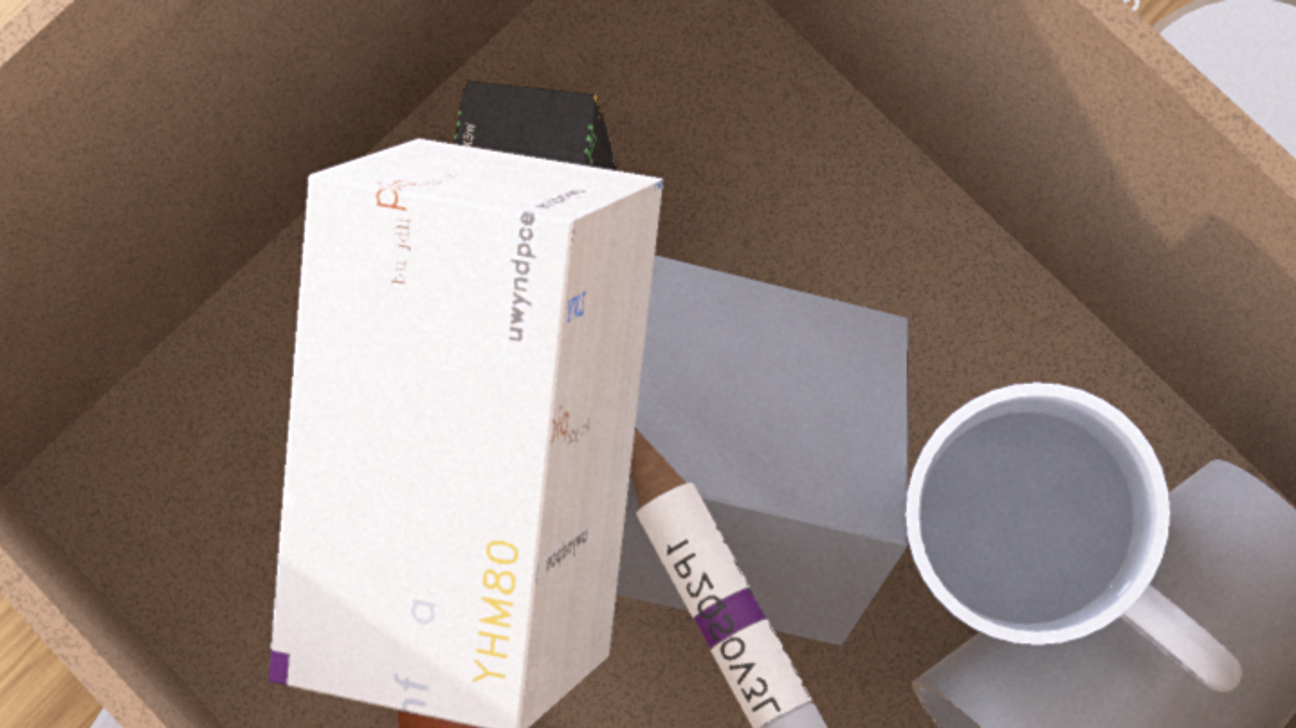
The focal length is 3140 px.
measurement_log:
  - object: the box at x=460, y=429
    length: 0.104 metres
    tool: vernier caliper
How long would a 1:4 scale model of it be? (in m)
0.026 metres
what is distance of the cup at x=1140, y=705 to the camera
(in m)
About 0.625 metres
